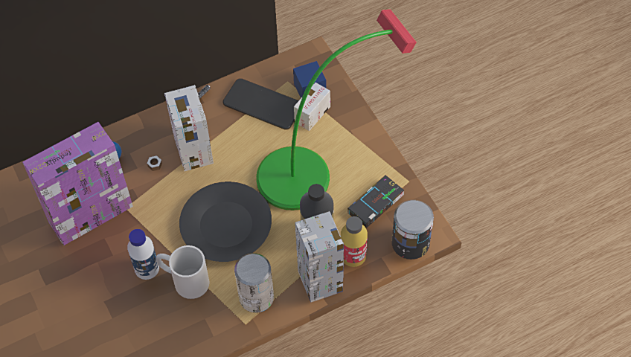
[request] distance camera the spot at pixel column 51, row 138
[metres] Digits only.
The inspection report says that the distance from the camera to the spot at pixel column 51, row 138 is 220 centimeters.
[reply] 2.2
